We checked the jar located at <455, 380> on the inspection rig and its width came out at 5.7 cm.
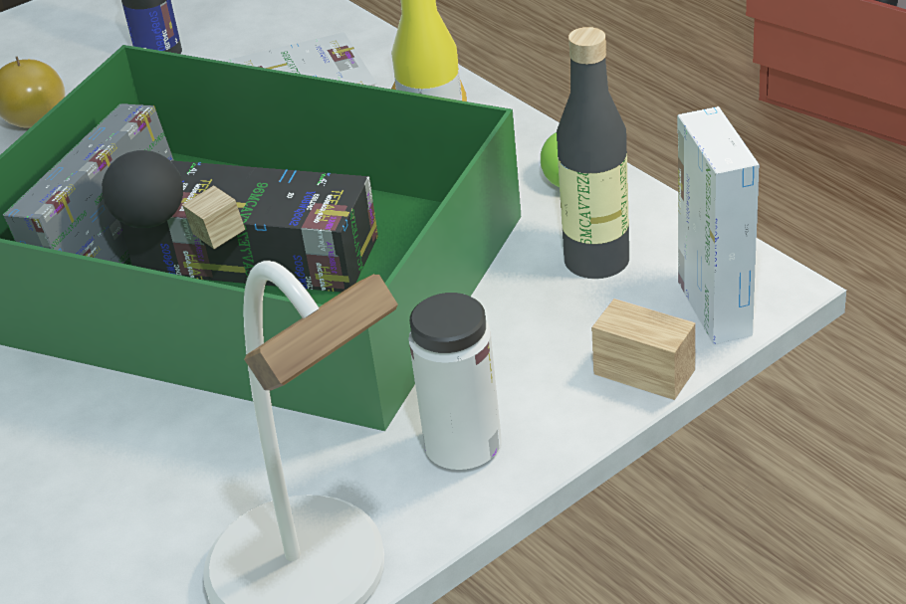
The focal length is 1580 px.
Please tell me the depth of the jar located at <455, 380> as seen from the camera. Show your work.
Physical size = 5.7 cm (as stated)
Opposite edges: (416, 385), (494, 376)
Size in the image = √((494 - 416)² + (385 - 376)²) = 79 px
Distance = focal length × physical size / size in the image = 1580 × 5.7 / 79 = 114.0 cm
